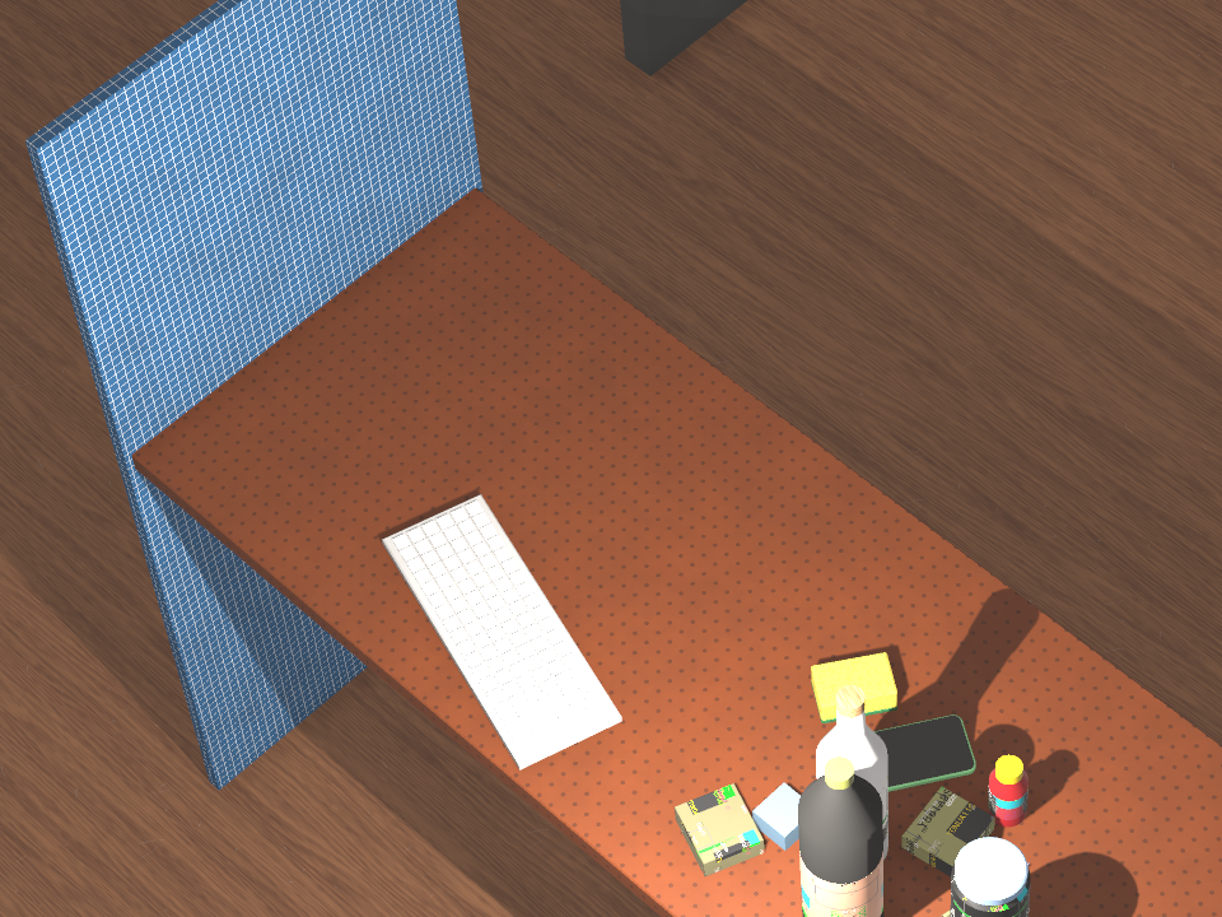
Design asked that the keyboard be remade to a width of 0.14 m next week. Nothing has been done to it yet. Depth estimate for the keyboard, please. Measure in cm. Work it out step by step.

Real size: about 12.8 cm
Edges: (454, 659), (547, 602)
Size in the image = sqrt((547 - 454)^2 + (659 - 602)^2) = 109 px
Focal length: about 3690 px
Depth = focal length * real size / size in the image = 3690 * 12.8 / 109 = 433.3 cm
